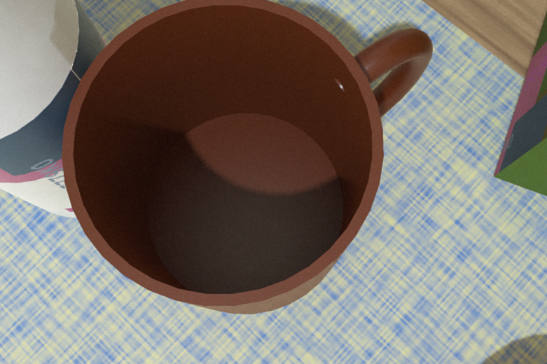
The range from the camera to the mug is 28.8 cm.
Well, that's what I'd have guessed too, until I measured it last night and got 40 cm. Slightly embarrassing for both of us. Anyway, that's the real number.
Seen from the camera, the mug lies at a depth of 40 cm.
